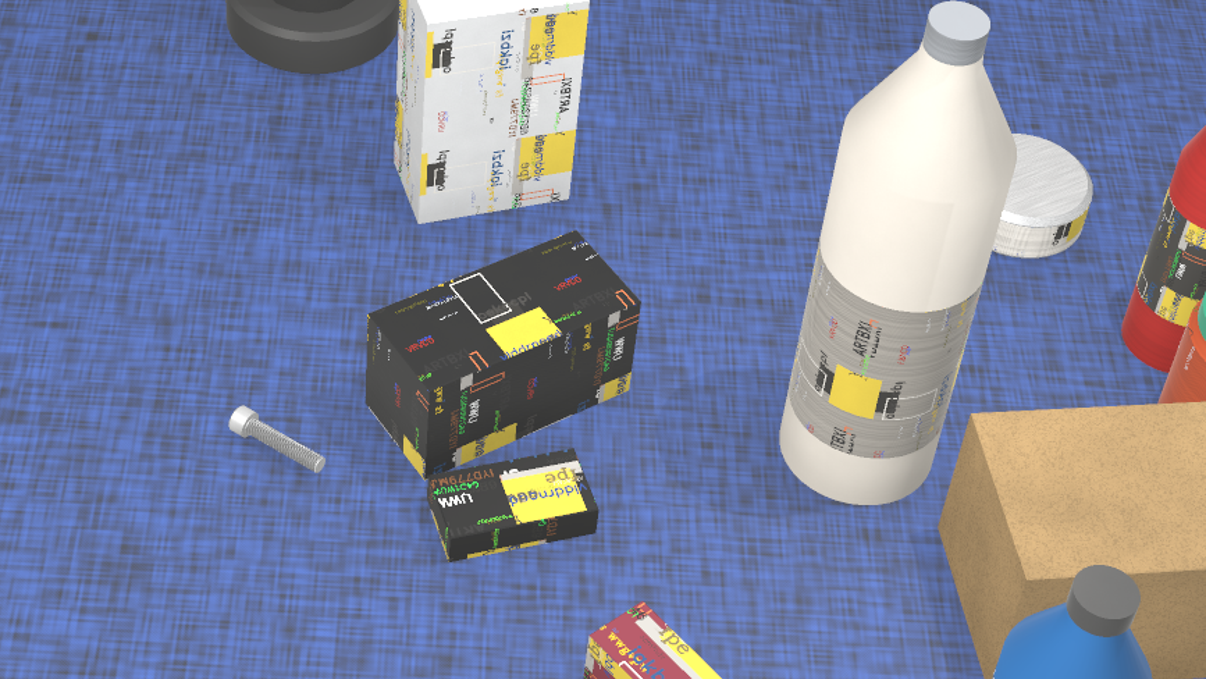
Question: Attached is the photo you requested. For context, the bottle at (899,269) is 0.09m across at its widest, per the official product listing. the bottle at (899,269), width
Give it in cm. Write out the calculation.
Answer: Actual size = 9.0 cm, as given
So the width is 9.0 cm.
